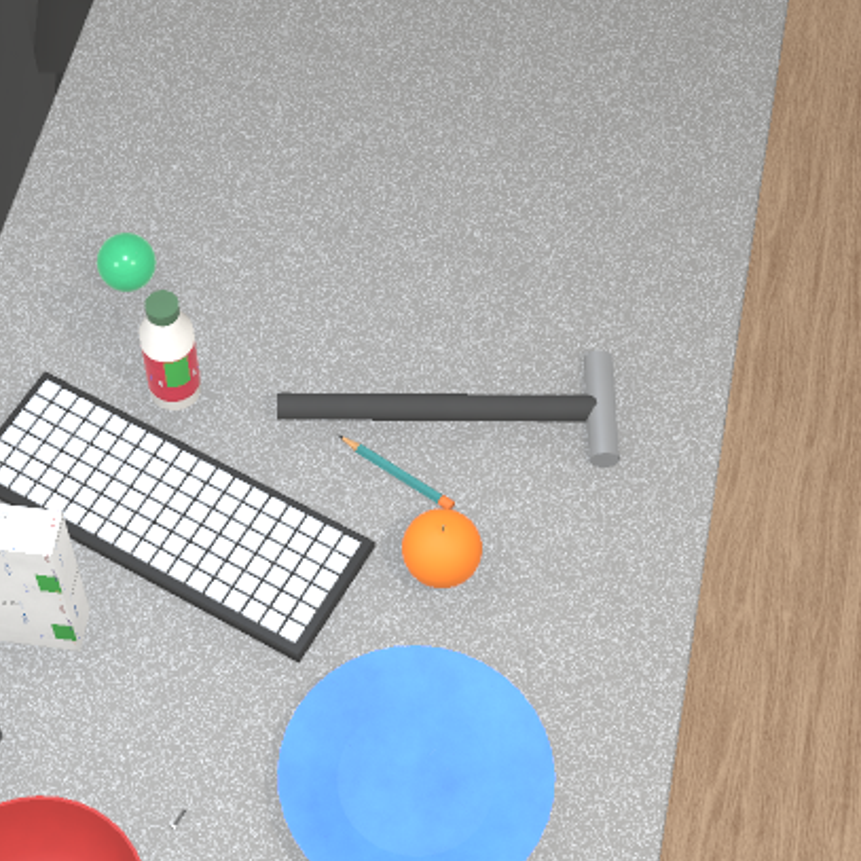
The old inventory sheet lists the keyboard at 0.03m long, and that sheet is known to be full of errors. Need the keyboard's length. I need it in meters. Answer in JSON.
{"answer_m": 0.36}
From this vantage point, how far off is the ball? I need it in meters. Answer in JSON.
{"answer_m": 1.87}
